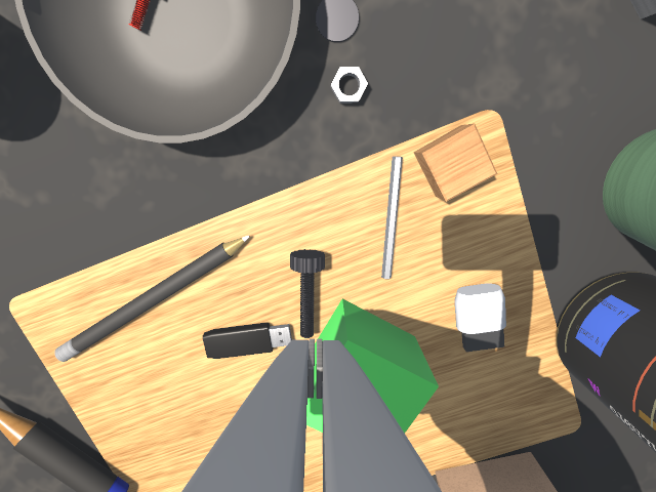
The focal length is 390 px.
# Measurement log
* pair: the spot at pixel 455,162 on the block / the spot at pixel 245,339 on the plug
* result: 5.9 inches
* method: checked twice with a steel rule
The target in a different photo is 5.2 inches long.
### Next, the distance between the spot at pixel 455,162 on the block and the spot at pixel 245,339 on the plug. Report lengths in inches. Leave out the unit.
5.9

